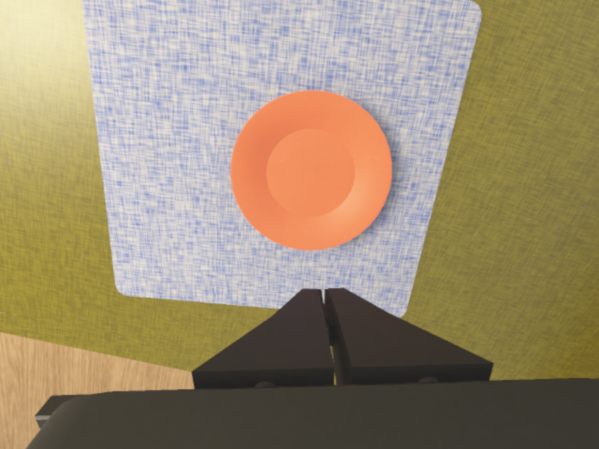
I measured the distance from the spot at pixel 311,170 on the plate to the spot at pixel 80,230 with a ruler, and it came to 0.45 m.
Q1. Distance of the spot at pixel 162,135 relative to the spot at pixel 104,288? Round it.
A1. It comes to 0.34 m.

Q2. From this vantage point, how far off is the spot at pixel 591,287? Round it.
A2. The depth is 0.64 m.

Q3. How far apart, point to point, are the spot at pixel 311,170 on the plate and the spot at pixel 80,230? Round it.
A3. It comes to 0.45 m.

